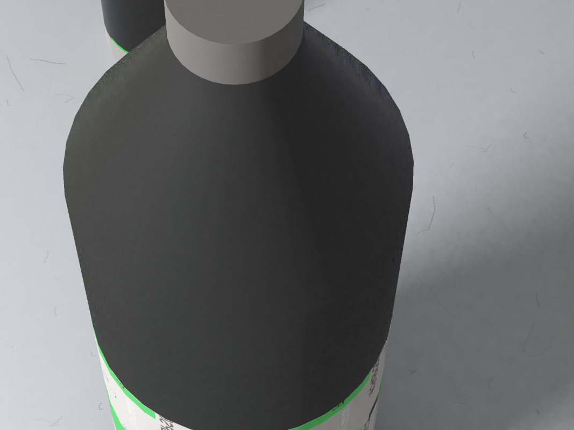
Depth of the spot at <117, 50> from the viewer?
Roughly 713 millimetres.
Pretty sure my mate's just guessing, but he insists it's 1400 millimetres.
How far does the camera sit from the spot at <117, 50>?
Roughly 713 millimetres.
